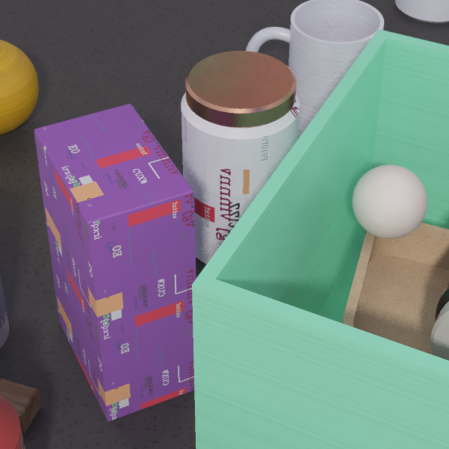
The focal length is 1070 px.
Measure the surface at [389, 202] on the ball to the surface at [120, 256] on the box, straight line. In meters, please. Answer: About 0.152 m.
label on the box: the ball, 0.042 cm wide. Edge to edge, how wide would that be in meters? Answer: I think there's been a mix-up: it looks like 0.042 m, not 0.042 cm.
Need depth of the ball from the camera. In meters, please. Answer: About 0.595 m.
